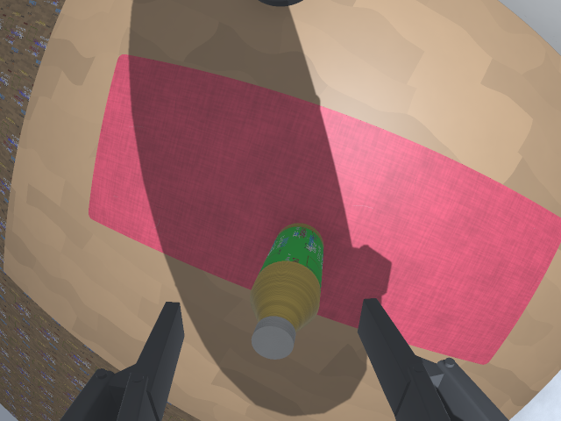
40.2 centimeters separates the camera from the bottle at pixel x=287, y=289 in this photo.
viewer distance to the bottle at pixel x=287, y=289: 40.2 centimeters
